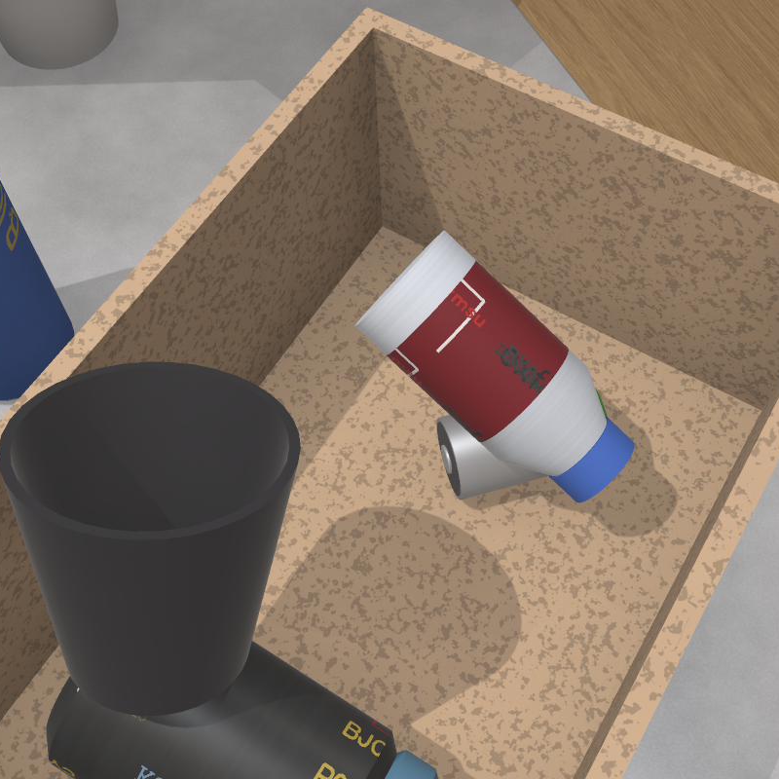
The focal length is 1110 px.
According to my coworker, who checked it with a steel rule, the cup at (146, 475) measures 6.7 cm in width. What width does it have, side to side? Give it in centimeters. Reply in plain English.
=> Measured across, the cup at (146, 475) comes to 6.7 cm.
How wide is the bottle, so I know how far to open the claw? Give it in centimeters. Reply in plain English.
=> Width-wise, the bottle comes in at 4.3 cm.
